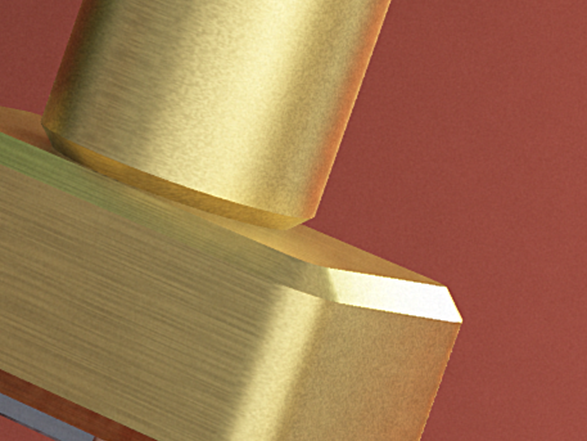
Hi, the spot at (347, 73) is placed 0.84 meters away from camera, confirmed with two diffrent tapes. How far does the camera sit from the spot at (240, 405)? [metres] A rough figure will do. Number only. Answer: 0.82
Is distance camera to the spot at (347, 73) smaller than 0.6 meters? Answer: nope
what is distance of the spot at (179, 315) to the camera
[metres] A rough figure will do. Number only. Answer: 0.82
